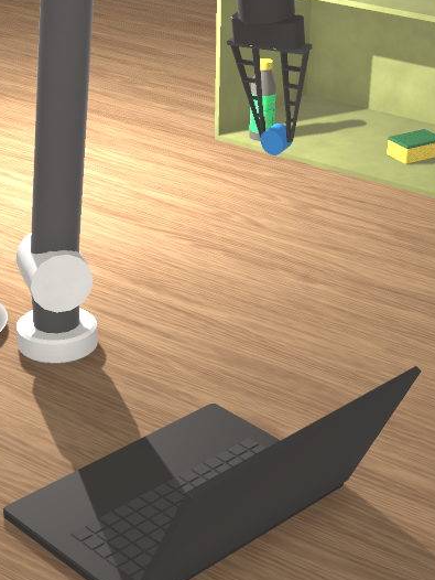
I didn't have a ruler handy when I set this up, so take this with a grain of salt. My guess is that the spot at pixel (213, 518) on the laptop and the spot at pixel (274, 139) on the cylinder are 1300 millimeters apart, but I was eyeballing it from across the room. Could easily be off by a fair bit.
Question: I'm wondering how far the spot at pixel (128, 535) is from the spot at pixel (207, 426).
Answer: Around 226 millimeters

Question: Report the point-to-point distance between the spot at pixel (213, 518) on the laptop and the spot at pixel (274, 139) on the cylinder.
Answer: Around 638 millimeters

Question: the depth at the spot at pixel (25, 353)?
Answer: Around 1644 millimeters

